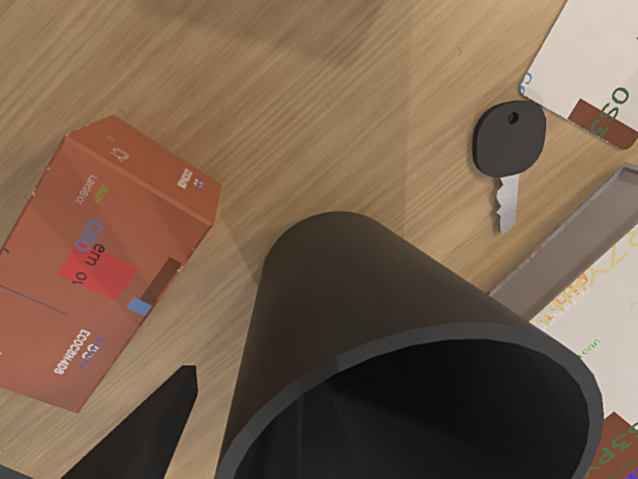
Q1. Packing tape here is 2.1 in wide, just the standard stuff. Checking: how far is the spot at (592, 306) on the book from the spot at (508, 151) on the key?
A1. Roughly 2.6 in

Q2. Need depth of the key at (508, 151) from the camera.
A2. Roughly 5.2 in

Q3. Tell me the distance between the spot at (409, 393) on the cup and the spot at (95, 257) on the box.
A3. Roughly 3.9 in

